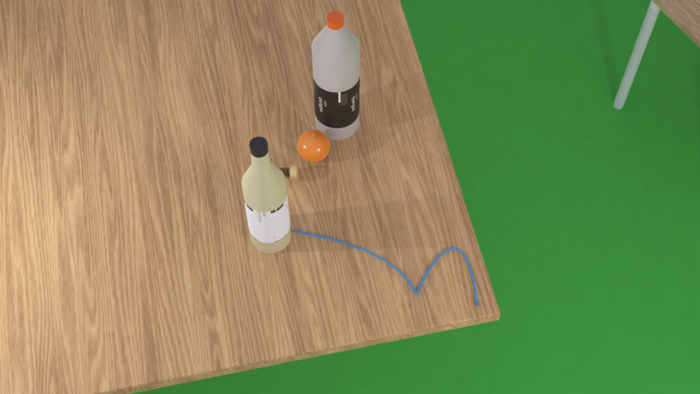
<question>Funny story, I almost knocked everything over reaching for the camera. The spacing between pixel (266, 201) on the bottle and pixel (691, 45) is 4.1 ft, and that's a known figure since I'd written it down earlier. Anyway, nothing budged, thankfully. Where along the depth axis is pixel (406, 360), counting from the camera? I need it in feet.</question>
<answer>5.8 ft</answer>
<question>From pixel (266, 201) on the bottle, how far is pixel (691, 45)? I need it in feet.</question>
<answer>4.1 ft</answer>
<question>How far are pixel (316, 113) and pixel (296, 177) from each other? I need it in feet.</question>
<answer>0.3 ft</answer>
